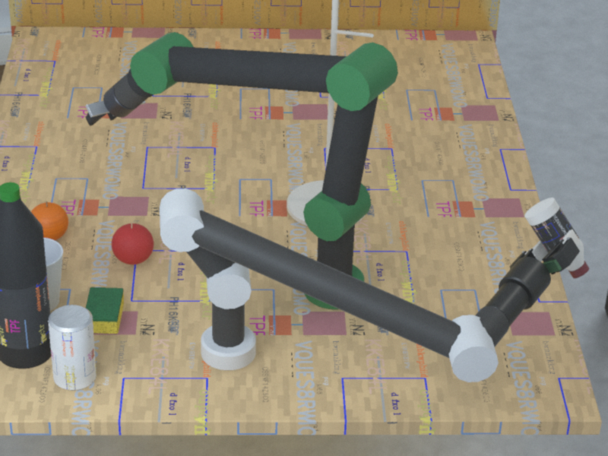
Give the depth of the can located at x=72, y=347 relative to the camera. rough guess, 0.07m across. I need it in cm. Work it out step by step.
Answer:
Actual span ≈ 6.4 cm
Edges: (51, 349), (93, 346)
Span in pixels = √((93 − 51)² + (349 − 346)²) = 42 px
Focal length ≈ 1540 px
Depth = focal length × actual span ÷ span in pixels = 1540 × 6.4 ÷ 42 = 234.7 cm
